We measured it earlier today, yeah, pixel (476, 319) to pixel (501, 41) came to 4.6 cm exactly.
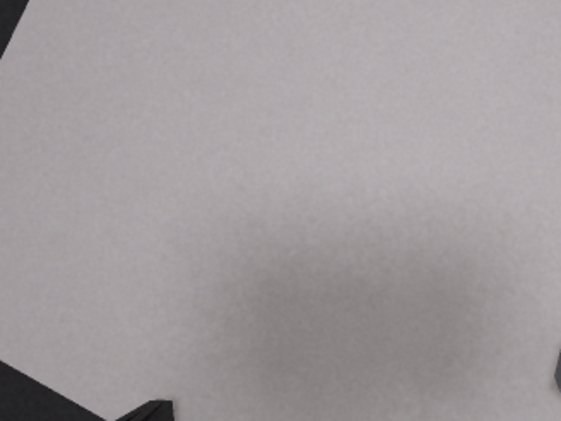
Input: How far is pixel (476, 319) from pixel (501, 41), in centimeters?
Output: 4.6 centimetres
